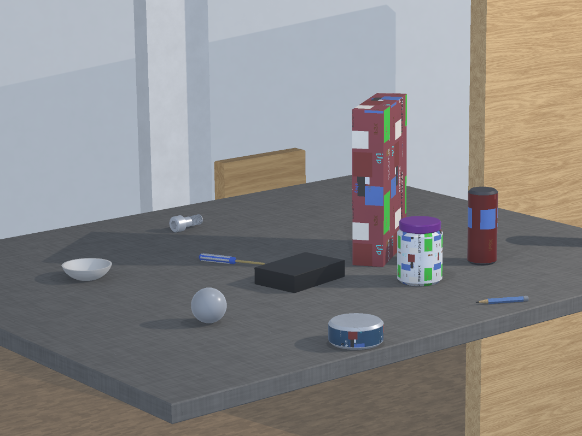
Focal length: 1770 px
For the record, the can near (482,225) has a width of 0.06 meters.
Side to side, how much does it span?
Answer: 0.06 meters.
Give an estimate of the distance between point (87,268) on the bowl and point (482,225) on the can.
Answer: 0.82 meters.
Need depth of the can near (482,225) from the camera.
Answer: 3.67 meters.
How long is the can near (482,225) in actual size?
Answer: 0.16 meters.
